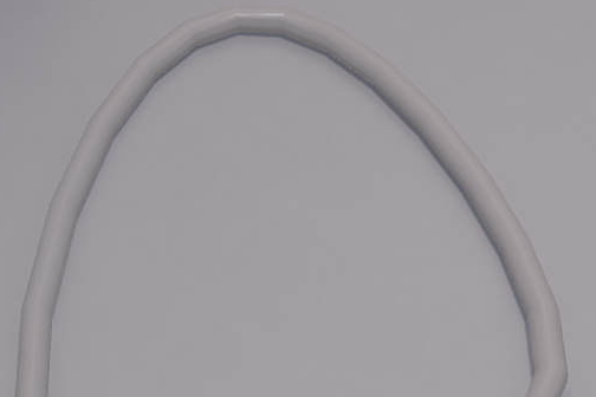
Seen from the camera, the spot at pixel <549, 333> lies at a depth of 11.5 inches.
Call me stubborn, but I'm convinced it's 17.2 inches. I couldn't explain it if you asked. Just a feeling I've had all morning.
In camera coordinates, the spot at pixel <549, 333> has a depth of 11.5 inches.
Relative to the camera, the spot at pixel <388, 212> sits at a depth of 12.5 inches.
